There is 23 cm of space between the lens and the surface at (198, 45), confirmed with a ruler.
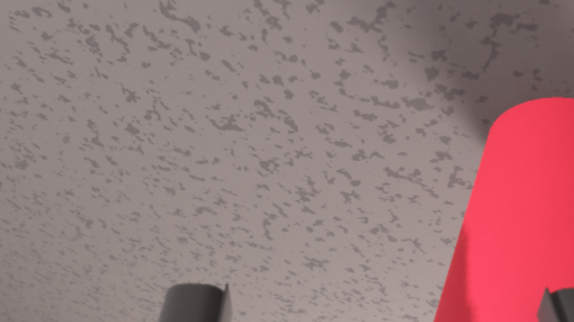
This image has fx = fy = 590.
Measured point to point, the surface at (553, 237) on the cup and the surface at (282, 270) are 23.3 cm apart.
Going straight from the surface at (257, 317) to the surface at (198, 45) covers 27.3 cm.
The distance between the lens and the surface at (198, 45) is 23 cm.
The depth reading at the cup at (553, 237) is 15.3 cm.
